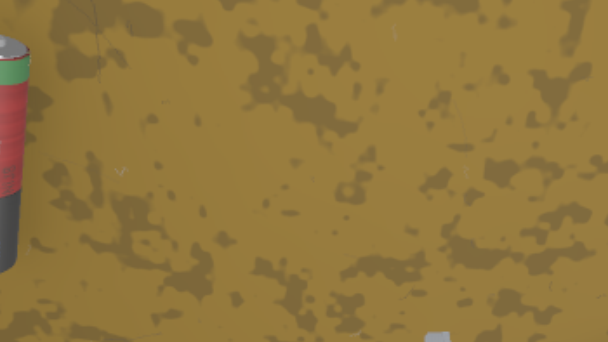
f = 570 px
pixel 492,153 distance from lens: 10.3cm
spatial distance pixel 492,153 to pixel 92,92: 7.2cm
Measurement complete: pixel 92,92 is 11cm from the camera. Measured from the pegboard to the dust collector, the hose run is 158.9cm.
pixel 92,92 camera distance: 11cm
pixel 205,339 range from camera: 13.4cm
